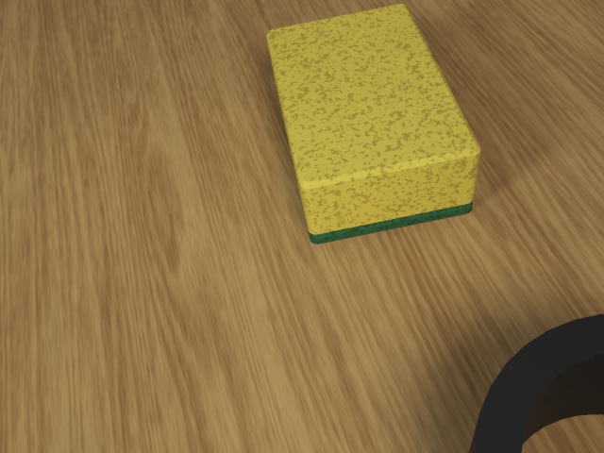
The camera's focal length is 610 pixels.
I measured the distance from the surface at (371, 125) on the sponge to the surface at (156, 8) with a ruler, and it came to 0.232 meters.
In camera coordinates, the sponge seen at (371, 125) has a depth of 0.265 meters.
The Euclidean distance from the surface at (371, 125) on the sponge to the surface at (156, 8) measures 0.232 meters.
